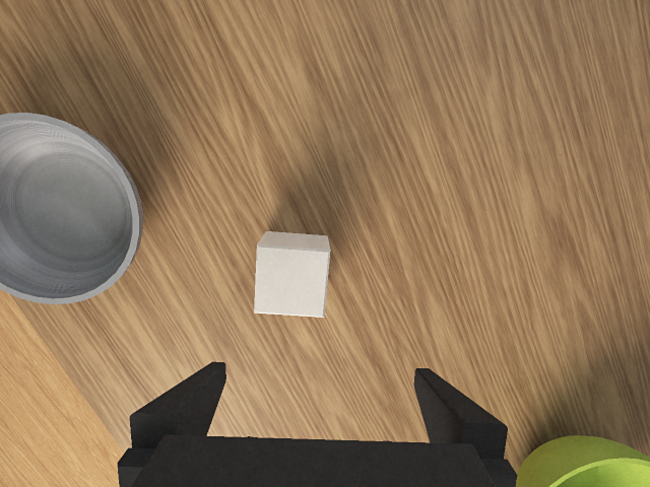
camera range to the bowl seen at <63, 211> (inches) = 7
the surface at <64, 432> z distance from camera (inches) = 39.8
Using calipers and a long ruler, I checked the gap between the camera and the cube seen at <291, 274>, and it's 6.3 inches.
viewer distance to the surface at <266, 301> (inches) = 6.4
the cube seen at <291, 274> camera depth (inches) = 6.3
